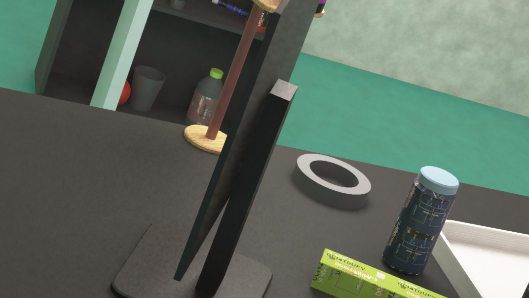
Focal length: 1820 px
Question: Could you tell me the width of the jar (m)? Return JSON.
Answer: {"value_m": 0.06}

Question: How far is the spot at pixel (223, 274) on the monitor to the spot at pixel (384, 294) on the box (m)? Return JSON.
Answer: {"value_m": 0.23}

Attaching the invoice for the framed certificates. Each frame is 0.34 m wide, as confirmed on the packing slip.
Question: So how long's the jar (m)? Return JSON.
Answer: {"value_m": 0.15}

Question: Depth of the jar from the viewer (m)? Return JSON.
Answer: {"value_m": 2.42}

